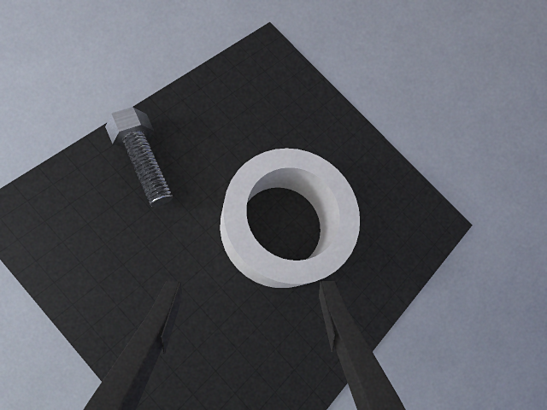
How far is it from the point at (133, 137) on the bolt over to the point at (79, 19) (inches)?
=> They're about 6.2 inches apart.
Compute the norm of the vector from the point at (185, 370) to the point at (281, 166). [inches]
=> Roughly 7 inches in a straight line.
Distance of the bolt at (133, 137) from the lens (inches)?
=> It's 11.3 inches away.
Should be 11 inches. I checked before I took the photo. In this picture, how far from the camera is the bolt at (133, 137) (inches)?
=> Depth: 11 inches.
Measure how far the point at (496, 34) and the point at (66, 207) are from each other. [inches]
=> It comes to 21 inches.
